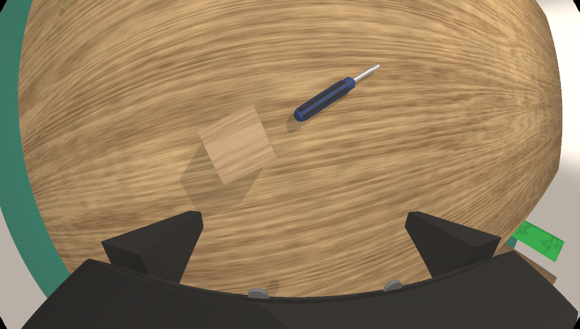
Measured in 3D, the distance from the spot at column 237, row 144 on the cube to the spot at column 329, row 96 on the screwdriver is 8.6 cm.
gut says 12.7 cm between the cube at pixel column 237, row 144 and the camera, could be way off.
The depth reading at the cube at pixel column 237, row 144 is 13.1 cm.
